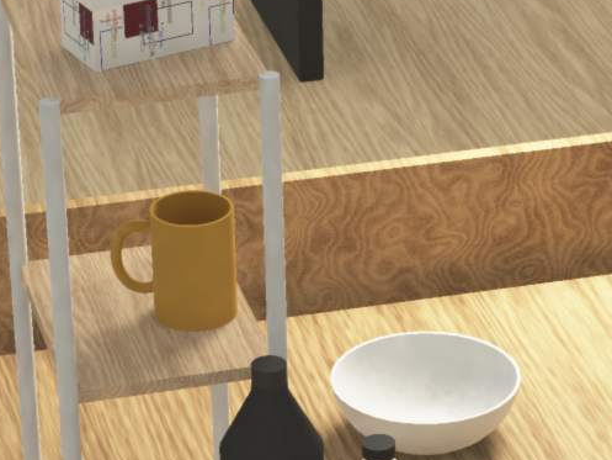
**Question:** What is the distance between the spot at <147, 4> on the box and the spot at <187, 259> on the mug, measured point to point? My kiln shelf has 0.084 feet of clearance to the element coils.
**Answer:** It's about 0.8 feet.

